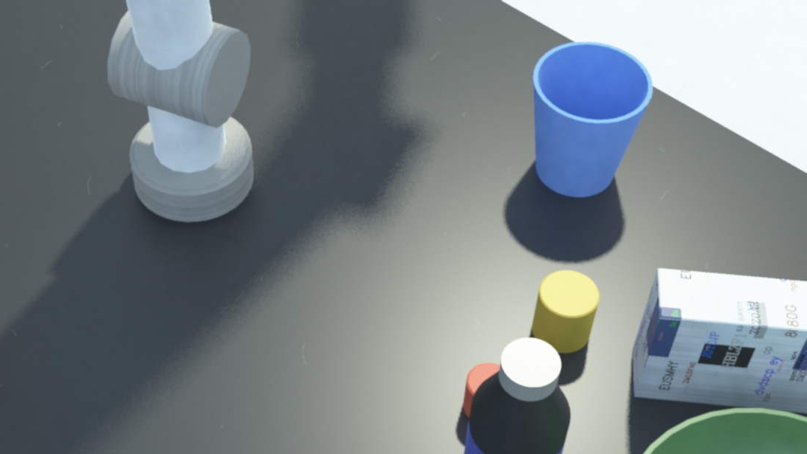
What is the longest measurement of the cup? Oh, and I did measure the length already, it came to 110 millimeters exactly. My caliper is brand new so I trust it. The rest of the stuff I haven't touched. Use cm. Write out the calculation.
Real size = 11.0 cm (given)
There's nothing to calculate: the length is 11.0 cm.
